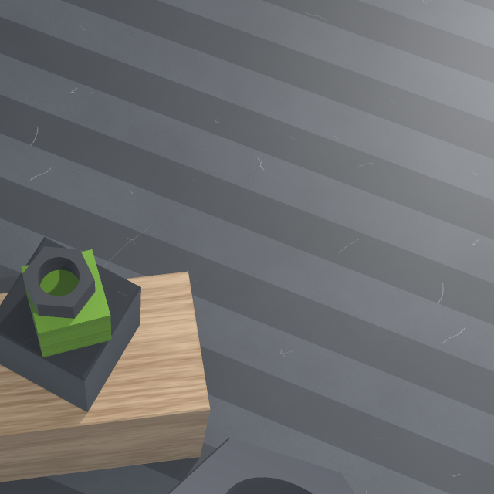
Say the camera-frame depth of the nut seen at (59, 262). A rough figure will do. 39 centimetres
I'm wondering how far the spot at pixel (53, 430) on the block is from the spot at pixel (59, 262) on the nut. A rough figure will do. 8 centimetres
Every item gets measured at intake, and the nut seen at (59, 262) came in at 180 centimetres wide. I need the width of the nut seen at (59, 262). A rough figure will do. Roughly 2 centimetres. The 180 centimetres figure must have the wrong number or unit.
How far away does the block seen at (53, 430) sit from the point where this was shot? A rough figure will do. 44 centimetres
